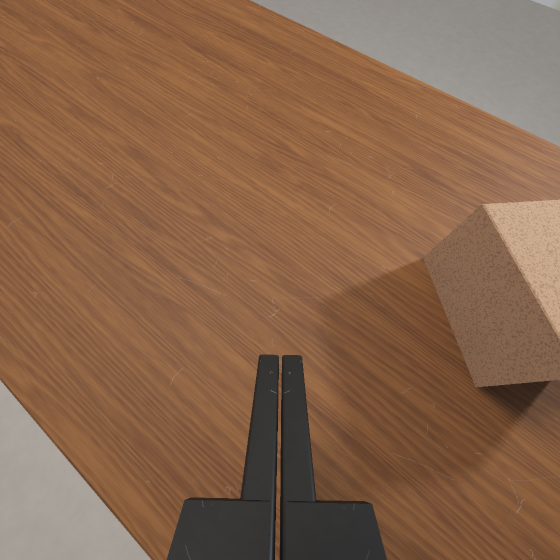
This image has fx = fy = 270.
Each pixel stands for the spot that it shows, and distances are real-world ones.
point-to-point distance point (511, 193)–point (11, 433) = 1399 millimeters
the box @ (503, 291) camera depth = 167 millimeters
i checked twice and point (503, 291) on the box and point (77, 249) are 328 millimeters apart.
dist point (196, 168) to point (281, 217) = 107 millimeters
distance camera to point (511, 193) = 299 millimeters
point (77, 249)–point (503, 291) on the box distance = 328 millimeters
